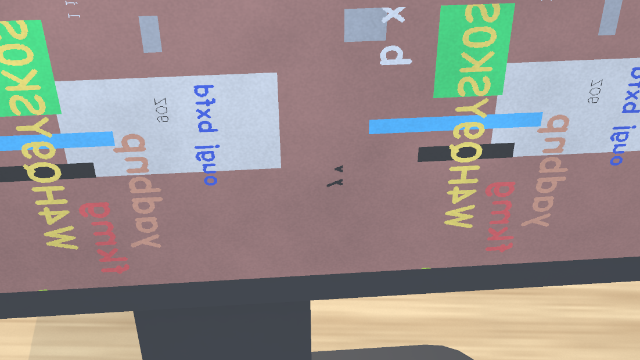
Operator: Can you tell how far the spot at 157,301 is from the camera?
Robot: The range from the camera to the spot at 157,301 is 26.7 centimeters.
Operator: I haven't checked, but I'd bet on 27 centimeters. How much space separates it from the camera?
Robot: The spot at 157,301 sits 26.7 centimeters from the camera.
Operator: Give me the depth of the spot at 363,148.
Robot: The range from the camera to the spot at 363,148 is 23.7 centimeters.
